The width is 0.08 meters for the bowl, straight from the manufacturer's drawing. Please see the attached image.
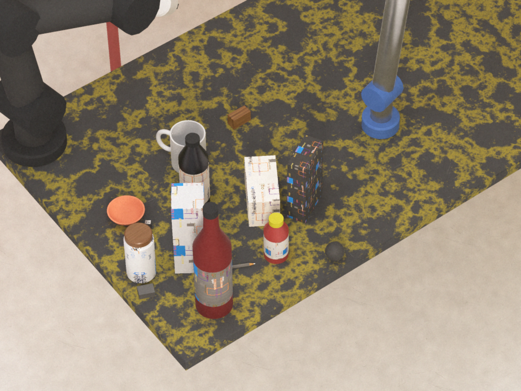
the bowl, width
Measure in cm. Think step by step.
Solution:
Physical size = 8.0 cm (from the question)
There's nothing to calculate: the width is 8.0 cm.
